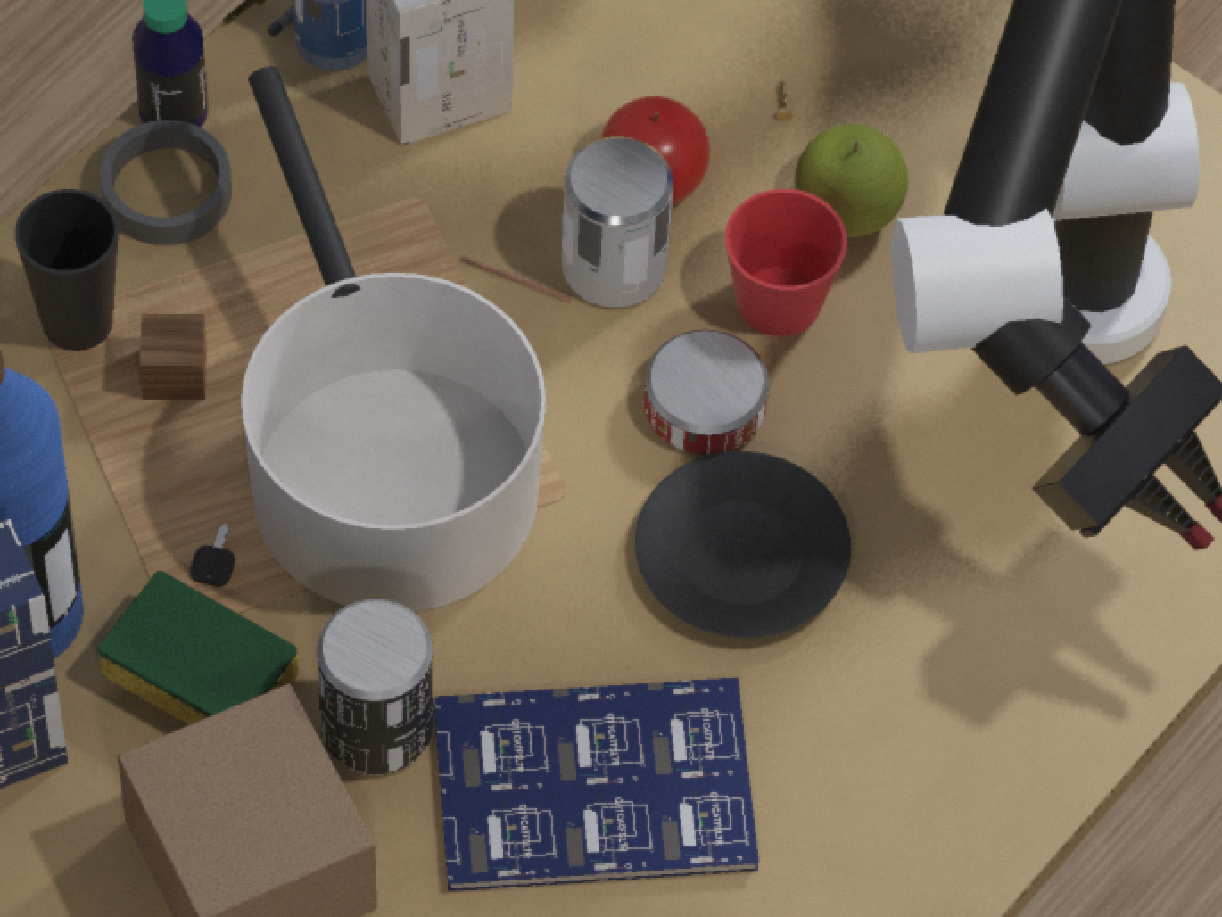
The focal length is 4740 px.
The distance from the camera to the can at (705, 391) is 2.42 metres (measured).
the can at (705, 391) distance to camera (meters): 2.42
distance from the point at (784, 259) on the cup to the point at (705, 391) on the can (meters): 0.1
